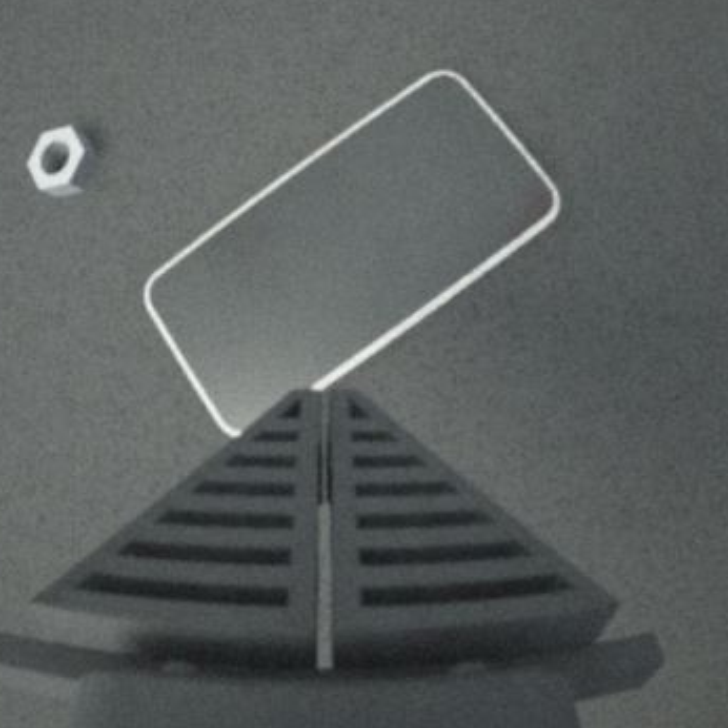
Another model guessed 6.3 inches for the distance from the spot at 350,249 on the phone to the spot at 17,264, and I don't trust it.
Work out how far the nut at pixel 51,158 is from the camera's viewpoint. Maybe 8.7 inches.
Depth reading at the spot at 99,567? Depth: 2.8 inches.
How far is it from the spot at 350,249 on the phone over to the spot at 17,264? They're about 5.9 inches apart.
